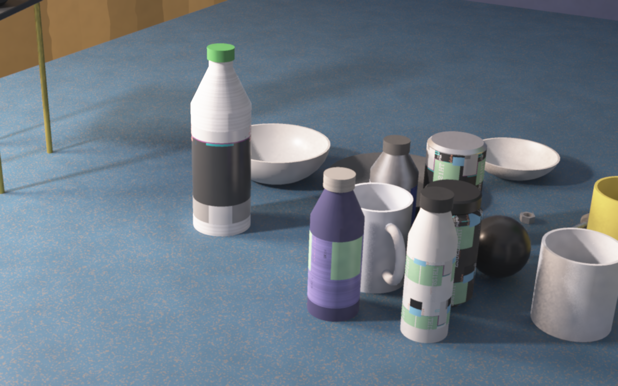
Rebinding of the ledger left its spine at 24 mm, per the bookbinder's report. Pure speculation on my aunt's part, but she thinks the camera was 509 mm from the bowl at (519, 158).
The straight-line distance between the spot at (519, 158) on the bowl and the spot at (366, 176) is 233 mm.
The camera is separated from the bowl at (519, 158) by 1281 mm.
